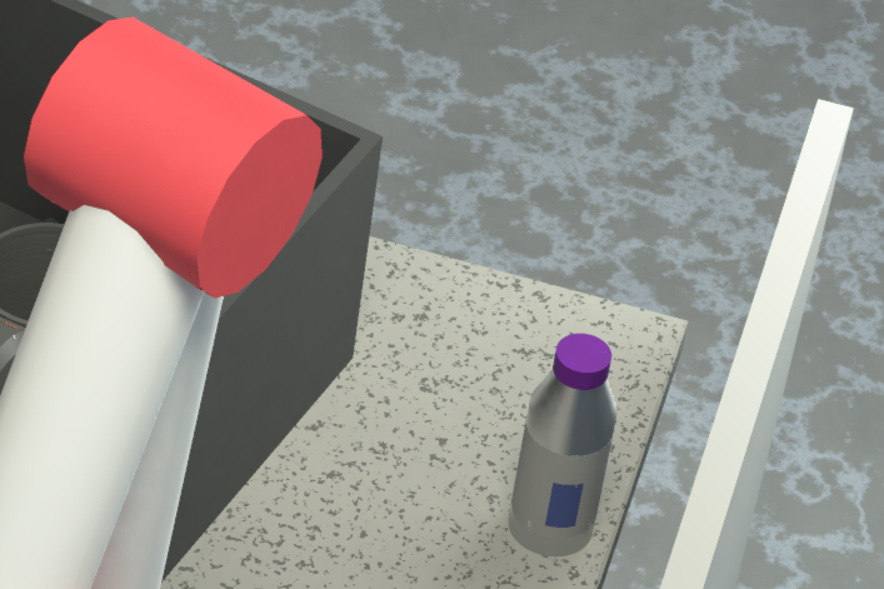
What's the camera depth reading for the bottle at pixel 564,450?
Estimated at 2.16 meters.
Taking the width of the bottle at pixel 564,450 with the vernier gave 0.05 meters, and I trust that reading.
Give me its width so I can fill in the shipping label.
0.05 meters
